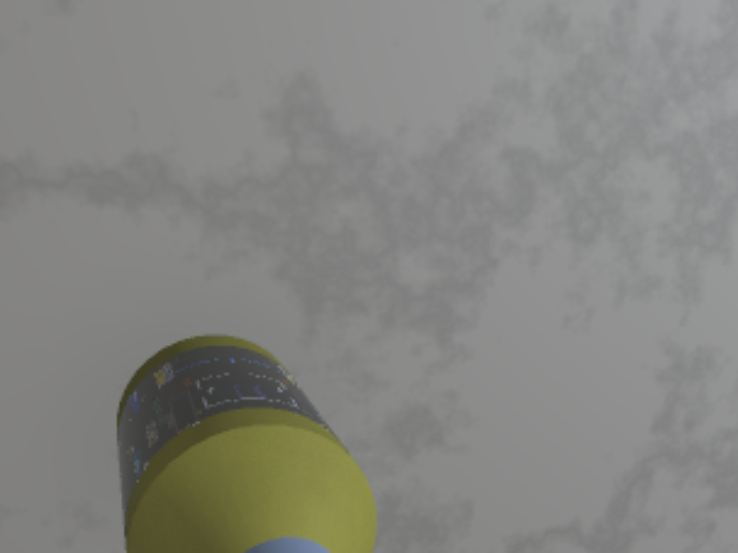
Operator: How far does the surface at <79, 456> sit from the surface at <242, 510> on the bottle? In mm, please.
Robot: Somewhere around 120 mm.
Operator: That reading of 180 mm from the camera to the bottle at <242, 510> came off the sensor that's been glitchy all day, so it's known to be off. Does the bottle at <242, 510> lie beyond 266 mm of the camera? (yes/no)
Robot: no
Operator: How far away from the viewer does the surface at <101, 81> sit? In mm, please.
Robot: It's about 274 mm away.
